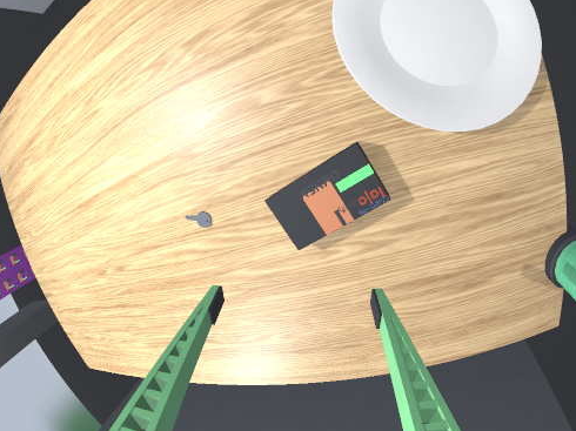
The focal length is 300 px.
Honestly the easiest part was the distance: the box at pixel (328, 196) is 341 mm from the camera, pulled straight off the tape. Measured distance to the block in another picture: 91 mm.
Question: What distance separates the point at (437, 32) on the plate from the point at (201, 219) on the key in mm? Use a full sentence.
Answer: The segment joining the point at (437, 32) on the plate and the point at (201, 219) on the key has a length of 405 mm.

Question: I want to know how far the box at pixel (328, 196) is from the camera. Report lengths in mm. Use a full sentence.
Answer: The z-distance from the camera to the box at pixel (328, 196) is 341 mm.

